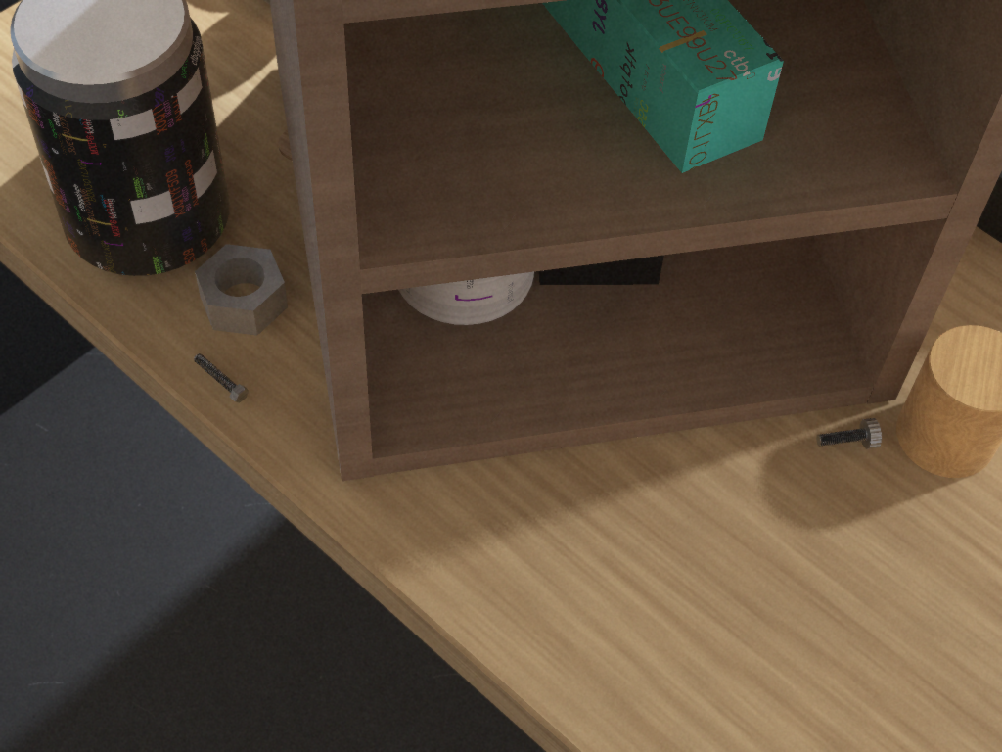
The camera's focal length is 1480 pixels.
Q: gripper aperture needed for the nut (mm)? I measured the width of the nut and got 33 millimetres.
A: 33 mm wide.
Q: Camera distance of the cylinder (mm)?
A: The depth is 549 mm.
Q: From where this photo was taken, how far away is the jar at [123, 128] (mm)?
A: Depth: 551 mm.
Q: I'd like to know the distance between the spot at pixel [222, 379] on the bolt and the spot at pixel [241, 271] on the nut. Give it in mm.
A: I get 53 mm.
